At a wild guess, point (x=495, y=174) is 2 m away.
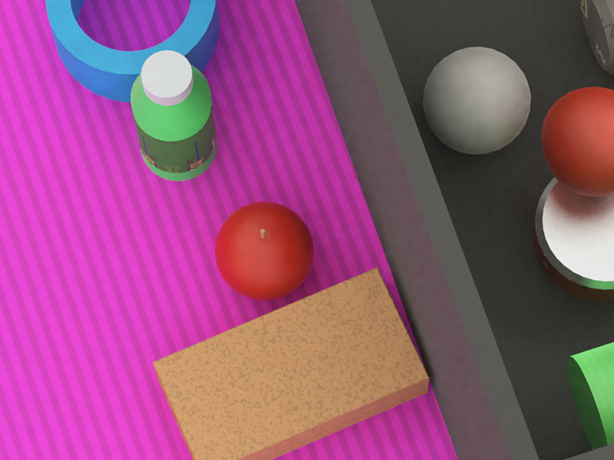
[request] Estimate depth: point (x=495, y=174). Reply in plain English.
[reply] Depth: 1.61 m.
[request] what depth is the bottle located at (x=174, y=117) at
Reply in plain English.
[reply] Approximately 1.53 m.
